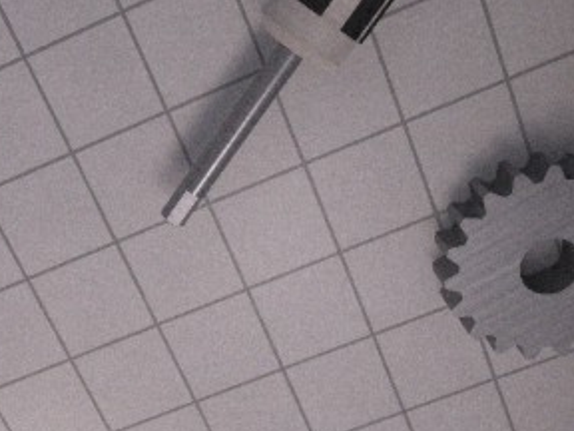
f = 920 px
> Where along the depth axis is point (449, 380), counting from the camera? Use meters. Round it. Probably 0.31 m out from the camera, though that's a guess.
0.28
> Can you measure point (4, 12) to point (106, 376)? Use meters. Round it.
0.11
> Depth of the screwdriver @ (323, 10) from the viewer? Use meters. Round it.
0.22
